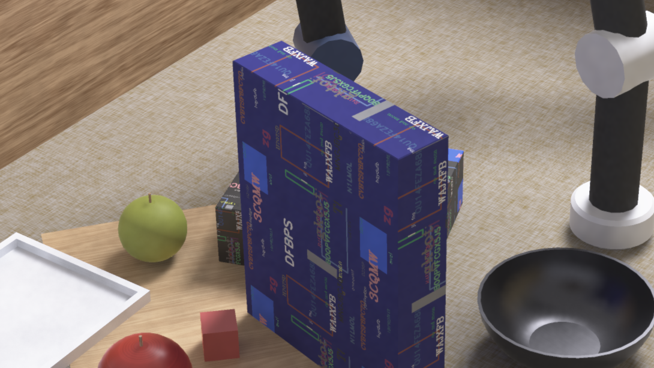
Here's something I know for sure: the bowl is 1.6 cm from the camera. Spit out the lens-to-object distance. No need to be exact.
I think there's been a mix-up: it looks like 1.6 m, not 1.6 cm.

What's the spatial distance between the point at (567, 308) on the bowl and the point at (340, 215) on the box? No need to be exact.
0.3 m

